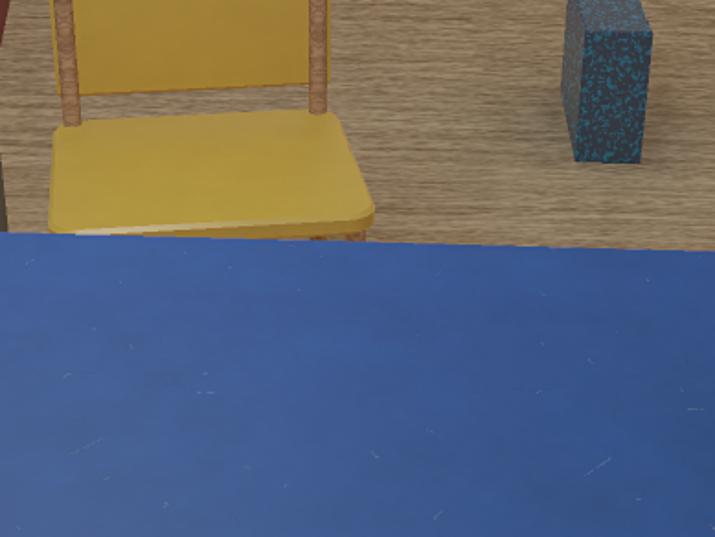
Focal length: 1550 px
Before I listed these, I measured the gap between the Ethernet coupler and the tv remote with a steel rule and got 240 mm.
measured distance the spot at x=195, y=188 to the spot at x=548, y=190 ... 1332 mm
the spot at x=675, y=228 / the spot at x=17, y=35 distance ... 2018 mm
